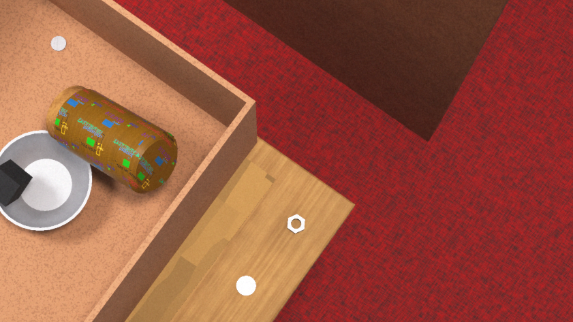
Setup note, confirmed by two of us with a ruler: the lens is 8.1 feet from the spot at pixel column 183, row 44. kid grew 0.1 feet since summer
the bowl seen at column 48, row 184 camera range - 5.6 feet
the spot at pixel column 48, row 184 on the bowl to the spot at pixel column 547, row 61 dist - 3.5 feet
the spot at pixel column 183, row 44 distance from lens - 8.1 feet
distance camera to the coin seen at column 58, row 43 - 5.7 feet
